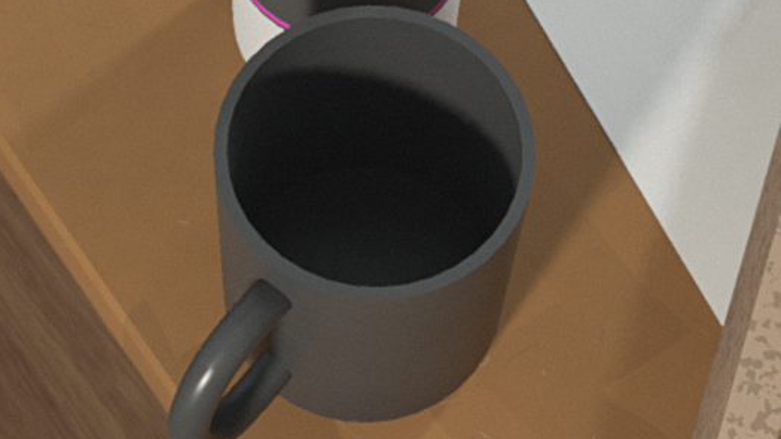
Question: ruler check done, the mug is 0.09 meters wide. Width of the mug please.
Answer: From what you told me, 0.09 meters.

